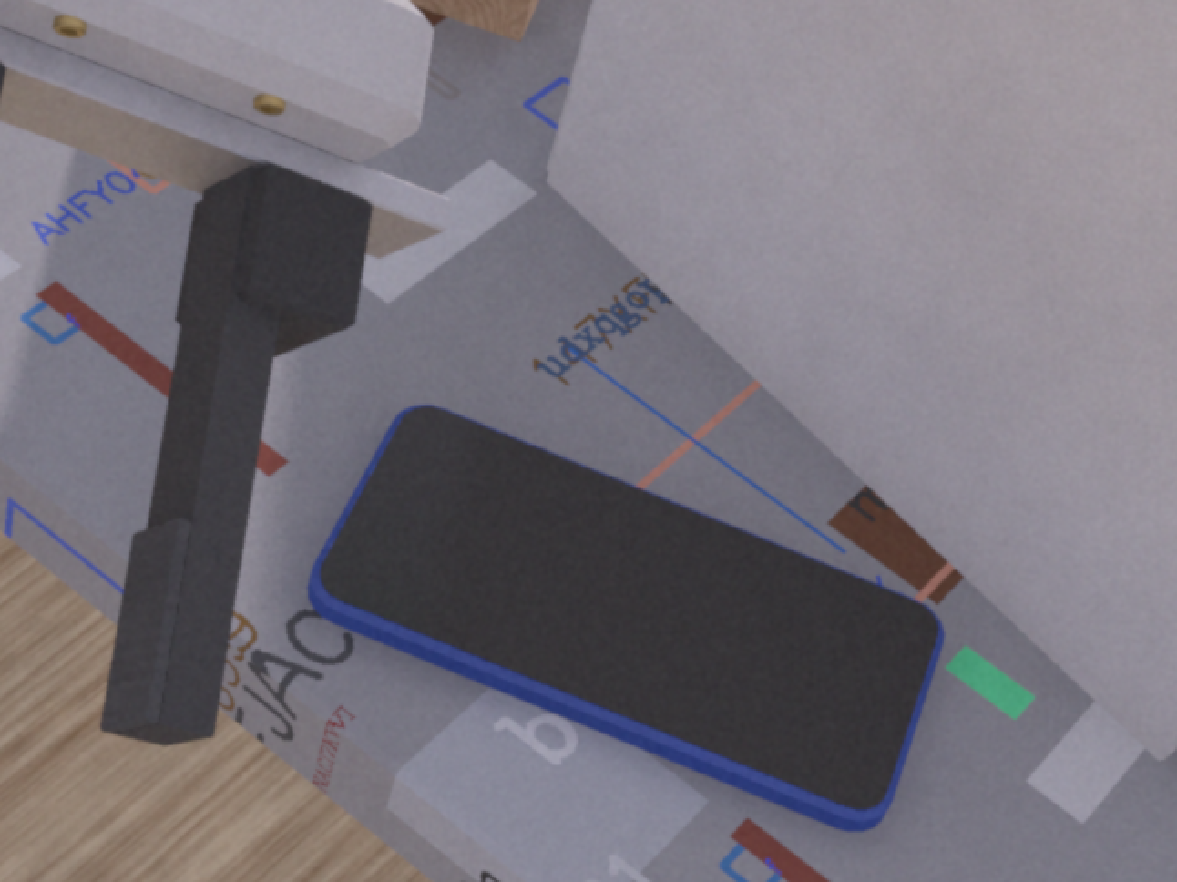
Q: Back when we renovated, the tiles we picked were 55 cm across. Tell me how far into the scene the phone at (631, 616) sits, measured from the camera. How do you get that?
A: True span ≈ 14.6 cm
Edges: (349, 499), (915, 730)
Span in the image = √((915 - 349)² + (730 - 499)²) = 611 px
Focal length ≈ 2750 px
Depth = focal length × true span / span in the image = 2750 × 14.6 / 611 = 65.7 cm
